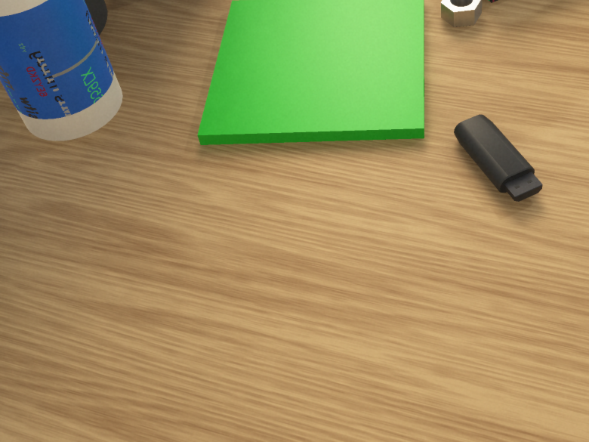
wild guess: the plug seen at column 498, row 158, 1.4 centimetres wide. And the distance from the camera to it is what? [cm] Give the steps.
True size ≈ 1.8 cm
Endpoints: (482, 171), (513, 145)
Apparent size = √((513 - 482)² + (171 - 145)²) = 40 px
Focal length ≈ 810 px
Distance from the camera = focal length · true size / apparent size = 810 · 1.8 / 40 = 36.5 cm
